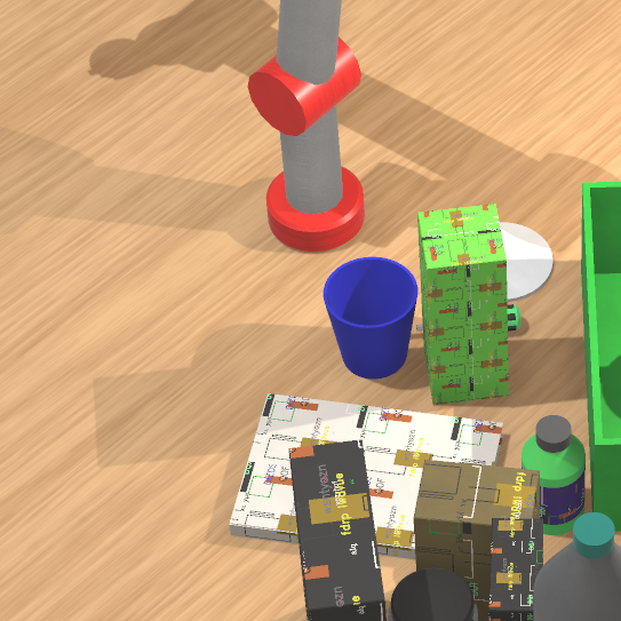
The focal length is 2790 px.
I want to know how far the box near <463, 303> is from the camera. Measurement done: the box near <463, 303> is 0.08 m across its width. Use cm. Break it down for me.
True span = 8.0 cm (given)
Opposite edges: (422, 306), (507, 302)
Span in pixels = √((507 - 422)² + (306 - 302)²) = 85 px
Depth = focal length · true span / span in pixels = 2790 · 8.0 / 85 = 262.6 cm
